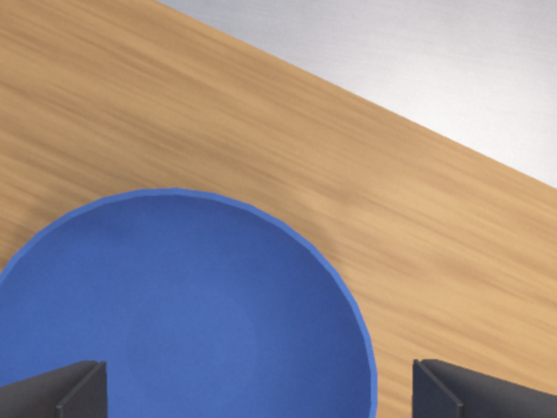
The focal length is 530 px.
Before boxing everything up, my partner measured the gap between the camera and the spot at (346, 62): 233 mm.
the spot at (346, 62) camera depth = 233 mm
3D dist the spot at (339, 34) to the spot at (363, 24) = 11 mm
